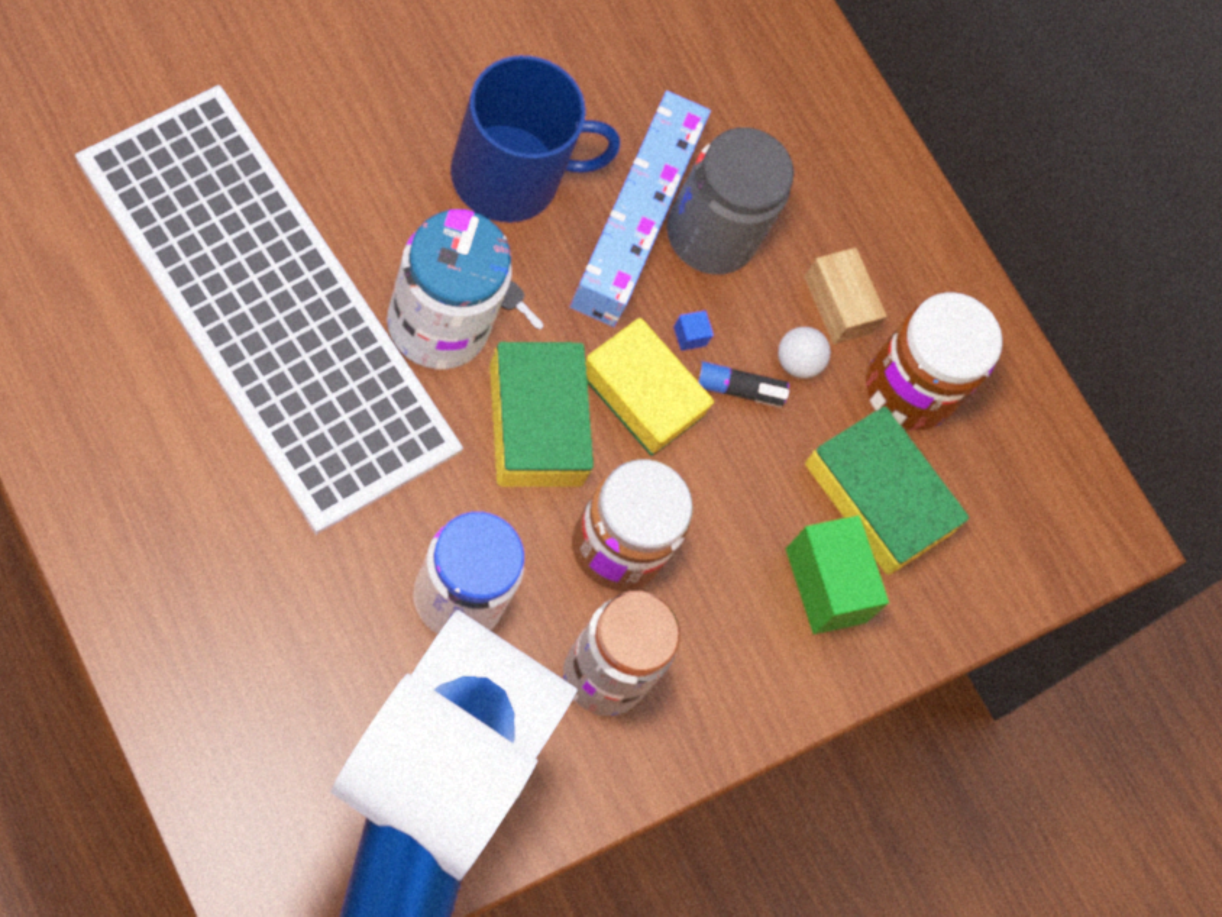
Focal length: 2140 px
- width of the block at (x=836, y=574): 0.06 meters.
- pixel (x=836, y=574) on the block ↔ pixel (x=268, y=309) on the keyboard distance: 0.47 meters.
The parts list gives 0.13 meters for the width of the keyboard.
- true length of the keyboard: 0.36 meters.
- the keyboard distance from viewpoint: 1.64 meters.
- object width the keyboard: 0.13 meters.
